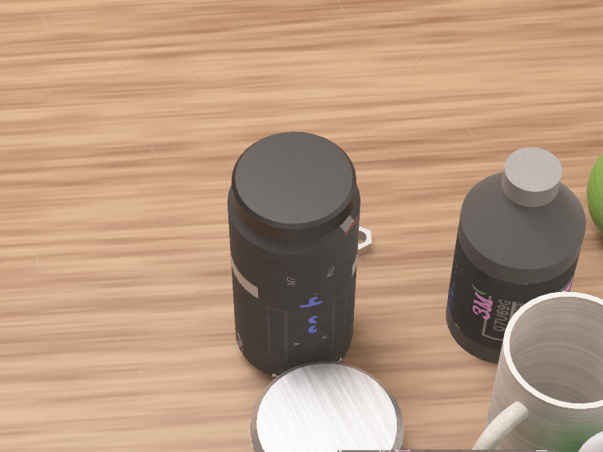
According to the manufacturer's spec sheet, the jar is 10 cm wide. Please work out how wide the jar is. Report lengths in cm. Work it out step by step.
Real size = 10.0 cm (from the question)
No estimate is needed, so the answer is 10.0 cm.
